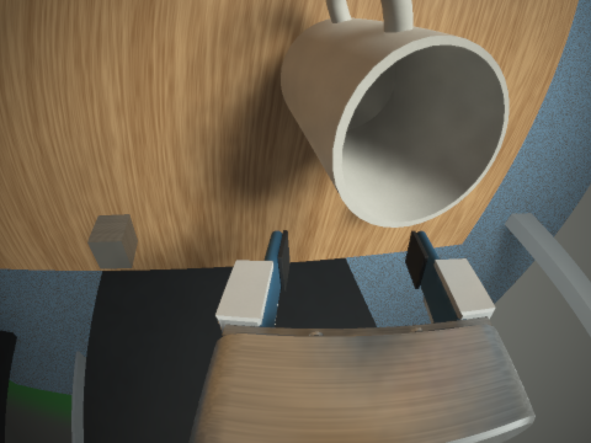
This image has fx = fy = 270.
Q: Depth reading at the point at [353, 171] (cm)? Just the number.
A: 13.3
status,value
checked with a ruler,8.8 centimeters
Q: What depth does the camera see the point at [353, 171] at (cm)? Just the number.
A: 8.8
